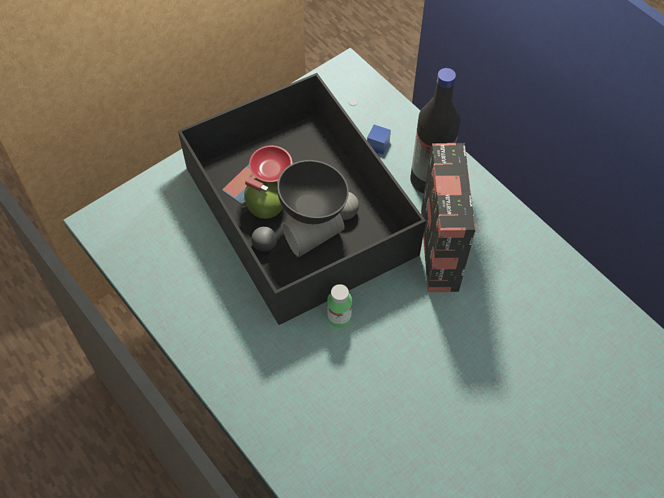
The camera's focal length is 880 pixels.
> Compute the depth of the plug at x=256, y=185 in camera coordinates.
162 cm
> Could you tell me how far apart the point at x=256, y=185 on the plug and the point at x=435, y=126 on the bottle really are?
34 cm
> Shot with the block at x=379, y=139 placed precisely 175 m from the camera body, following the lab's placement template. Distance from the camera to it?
I think there's been a mix-up: it looks like 175 cm, not 175 m.
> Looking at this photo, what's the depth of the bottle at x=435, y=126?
156 cm
